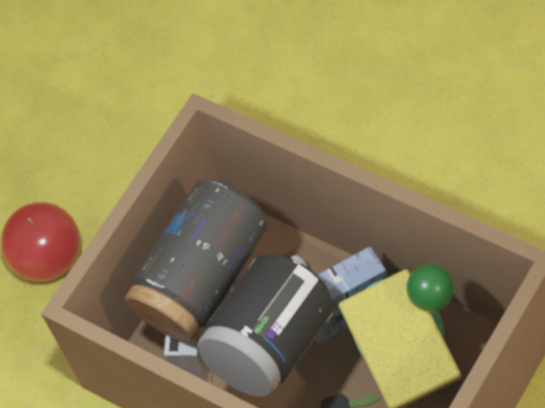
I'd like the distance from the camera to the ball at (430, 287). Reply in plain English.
I'd estimate 1.64 meters.

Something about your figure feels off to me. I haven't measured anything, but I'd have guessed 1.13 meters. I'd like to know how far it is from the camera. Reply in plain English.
Estimated at 1.64 meters.

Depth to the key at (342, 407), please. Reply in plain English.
Its depth is about 1.75 meters.

